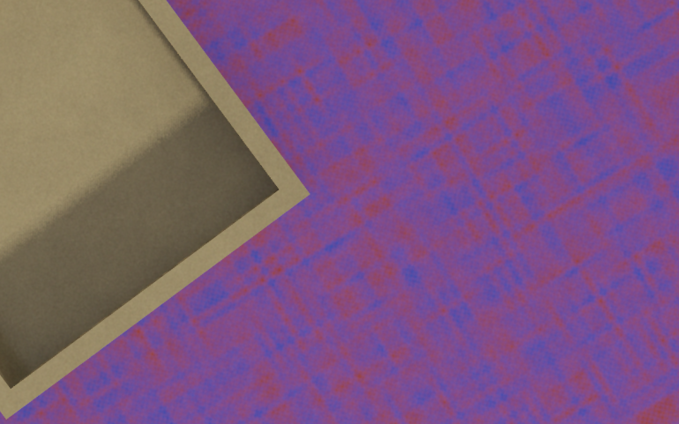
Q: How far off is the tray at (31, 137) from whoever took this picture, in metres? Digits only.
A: 0.315
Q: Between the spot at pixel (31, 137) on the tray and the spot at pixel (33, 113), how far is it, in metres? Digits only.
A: 0.007
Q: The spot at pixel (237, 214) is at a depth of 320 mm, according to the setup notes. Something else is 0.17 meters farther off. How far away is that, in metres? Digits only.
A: 0.49
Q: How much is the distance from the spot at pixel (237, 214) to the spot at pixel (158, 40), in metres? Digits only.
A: 0.053
